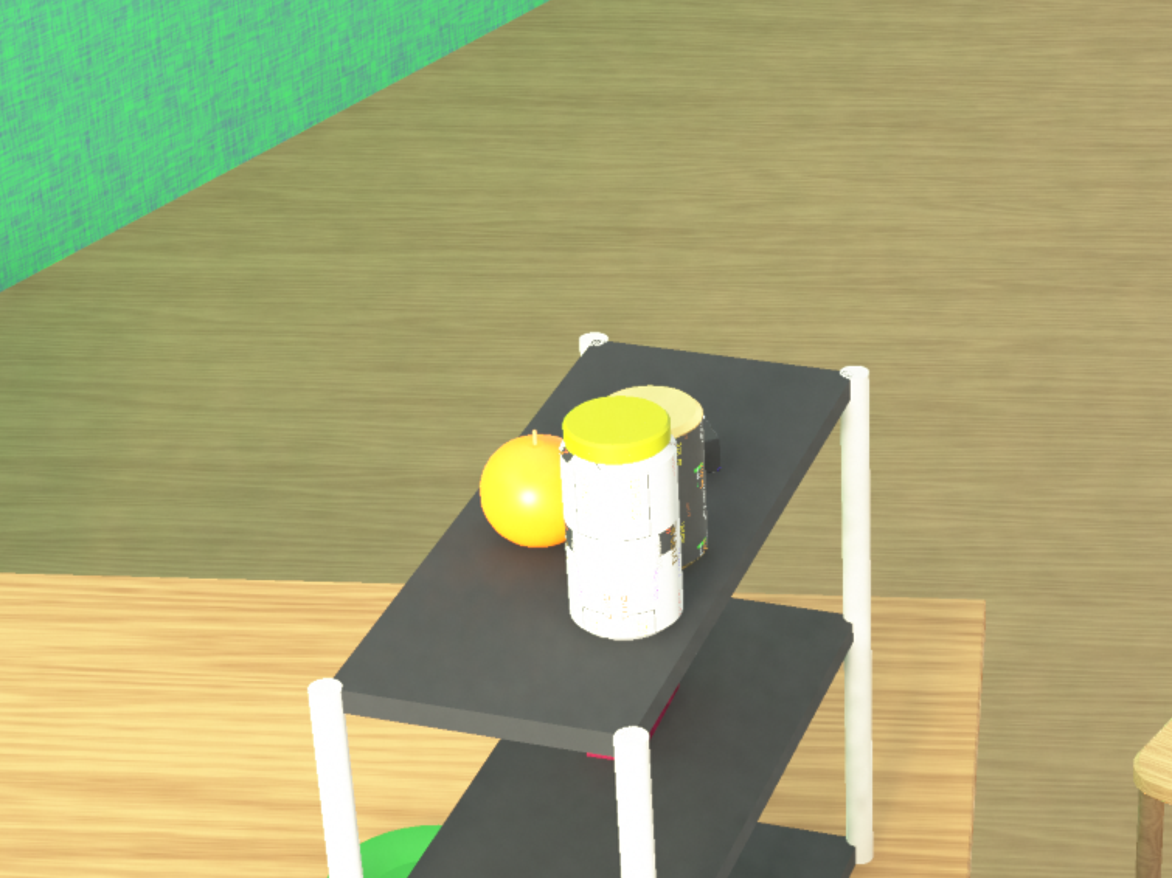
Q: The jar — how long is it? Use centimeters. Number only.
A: 16
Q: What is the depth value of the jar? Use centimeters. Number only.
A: 211
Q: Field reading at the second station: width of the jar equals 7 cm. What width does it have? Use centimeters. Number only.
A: 7
